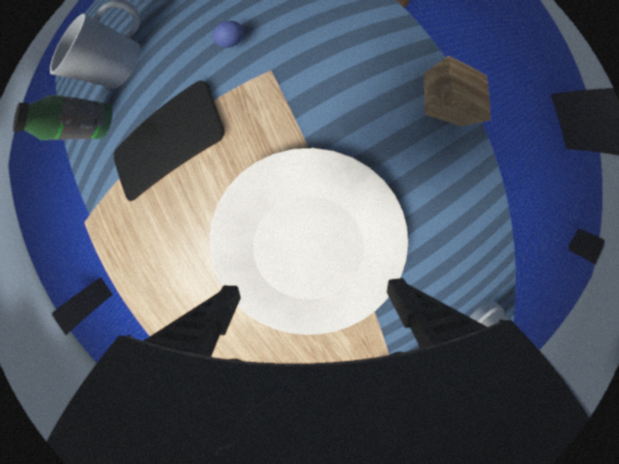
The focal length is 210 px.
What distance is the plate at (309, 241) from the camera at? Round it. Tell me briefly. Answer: The camera is 20 centimetres from the plate at (309, 241).
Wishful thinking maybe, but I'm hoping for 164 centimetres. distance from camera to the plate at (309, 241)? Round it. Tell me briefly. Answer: I'd say 20 centimetres.
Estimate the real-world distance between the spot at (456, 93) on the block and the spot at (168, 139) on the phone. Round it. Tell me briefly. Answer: Around 27 centimetres, point to point.
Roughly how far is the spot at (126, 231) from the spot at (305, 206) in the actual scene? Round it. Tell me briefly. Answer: That's roughly 24 centimetres.
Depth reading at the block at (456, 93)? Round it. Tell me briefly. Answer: Close to 11 centimetres.
